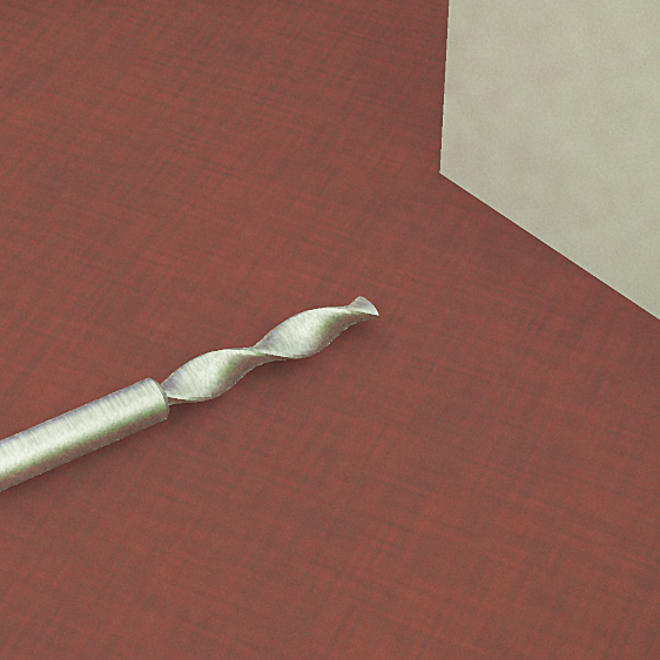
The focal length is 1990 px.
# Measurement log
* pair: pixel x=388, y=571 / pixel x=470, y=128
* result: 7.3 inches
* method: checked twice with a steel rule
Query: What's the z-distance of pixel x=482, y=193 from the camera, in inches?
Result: 29.7 inches.
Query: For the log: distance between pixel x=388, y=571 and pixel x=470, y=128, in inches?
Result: 7.3 inches.
